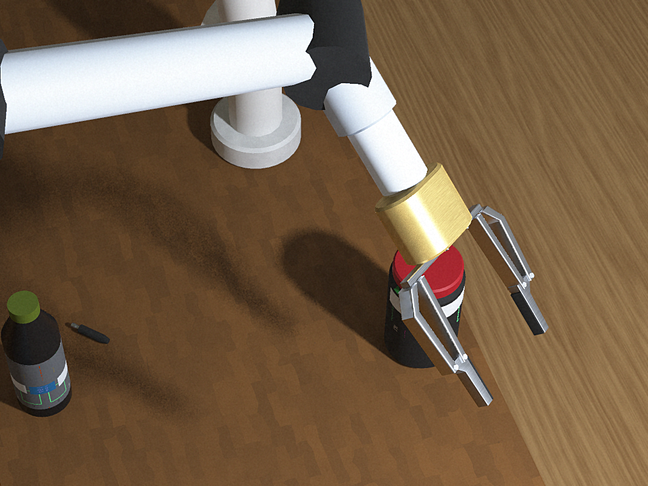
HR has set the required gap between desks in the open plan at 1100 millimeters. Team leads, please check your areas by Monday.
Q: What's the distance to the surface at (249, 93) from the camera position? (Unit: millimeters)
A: 1698
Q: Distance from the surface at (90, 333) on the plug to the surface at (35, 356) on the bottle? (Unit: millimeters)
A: 144
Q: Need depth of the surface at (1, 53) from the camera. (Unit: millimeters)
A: 987
